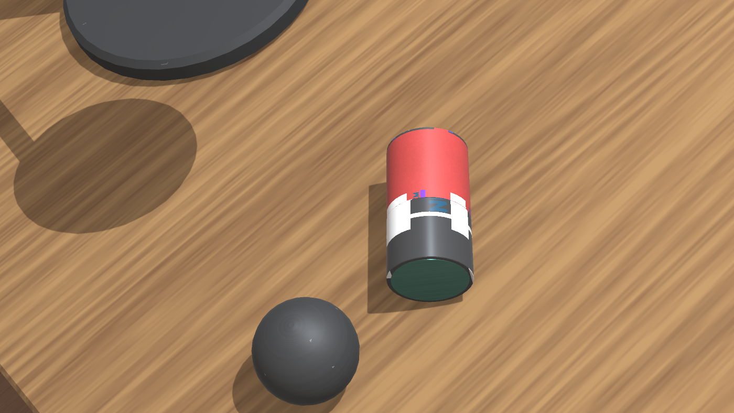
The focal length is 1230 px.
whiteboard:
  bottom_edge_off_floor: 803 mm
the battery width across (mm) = 32
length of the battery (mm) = 68
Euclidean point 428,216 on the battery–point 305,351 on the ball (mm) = 70
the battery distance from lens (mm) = 458
